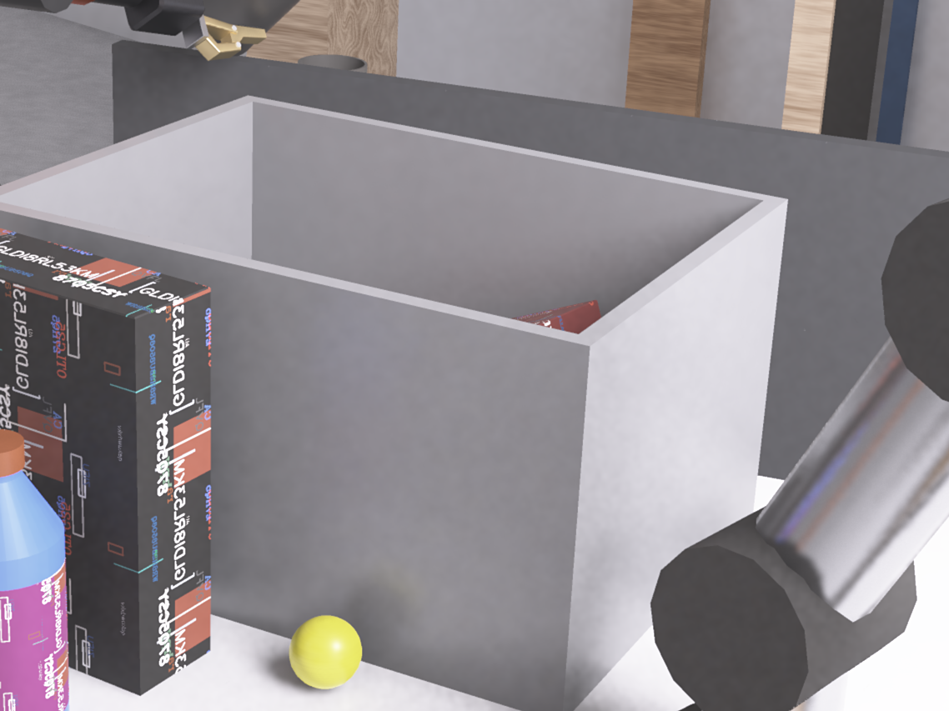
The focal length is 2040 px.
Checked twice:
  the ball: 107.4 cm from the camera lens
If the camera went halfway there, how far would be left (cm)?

53.7 cm

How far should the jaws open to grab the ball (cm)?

3.8 cm

